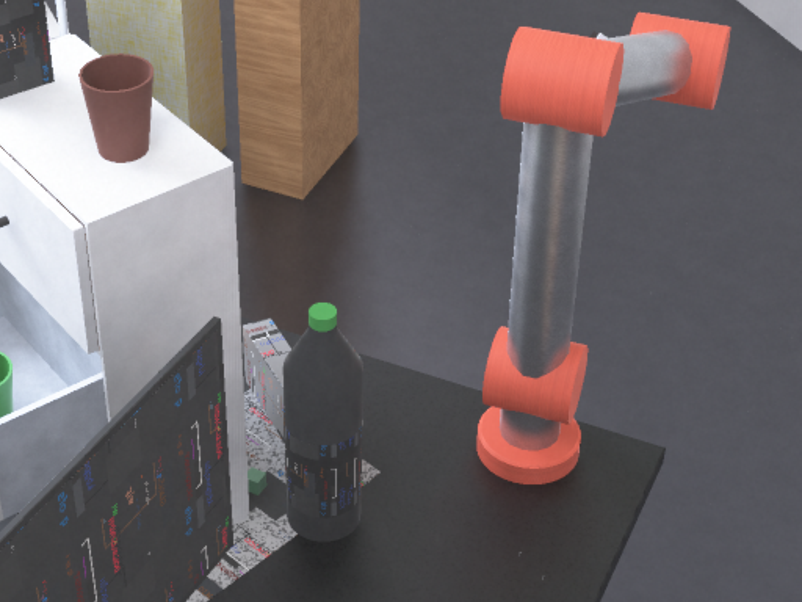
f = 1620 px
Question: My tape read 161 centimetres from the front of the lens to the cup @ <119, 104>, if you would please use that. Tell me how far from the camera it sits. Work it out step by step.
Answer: Distance ≈ 161.0 cm (from the question)
There's nothing to calculate: the depth is 161.0 cm.
